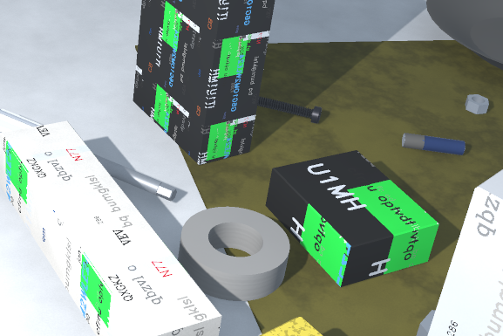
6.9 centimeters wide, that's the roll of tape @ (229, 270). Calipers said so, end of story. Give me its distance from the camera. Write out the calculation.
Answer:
Physical size = 6.9 cm (given)
Edge pixels: (180, 244), (286, 263)
Size in the image = sqrt((286 - 180)^2 + (263 - 244)^2) = 108 px
Focal length: about 980 px
Depth = focal length * physical size / size in the image = 980 * 6.9 / 108 = 62.6 cm
